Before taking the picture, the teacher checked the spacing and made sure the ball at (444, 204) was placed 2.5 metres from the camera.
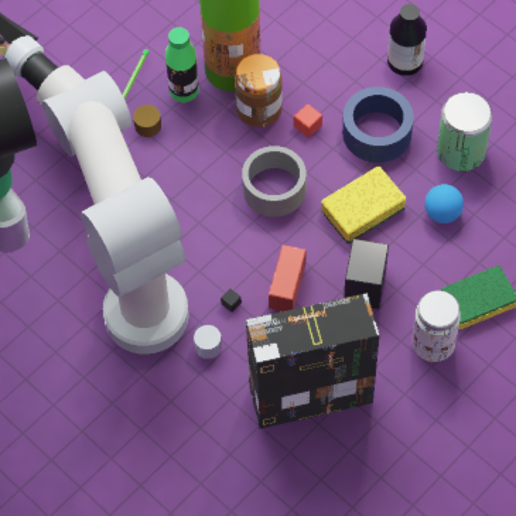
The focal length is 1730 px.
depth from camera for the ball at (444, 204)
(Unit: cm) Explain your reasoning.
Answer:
Depth = 250.0 cm (given)
There's nothing to calculate: the depth is 250.0 cm.
